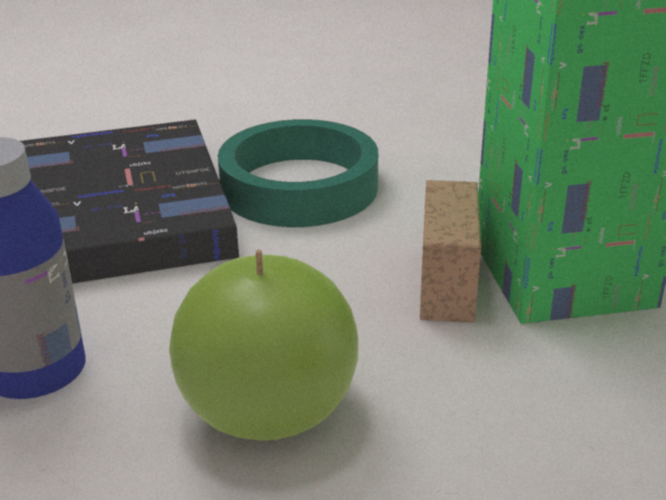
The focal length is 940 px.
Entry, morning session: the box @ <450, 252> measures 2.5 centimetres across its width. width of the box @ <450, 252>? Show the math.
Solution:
Actual span ~ 2.5 cm (from the question)
Answer: 2.5 cm
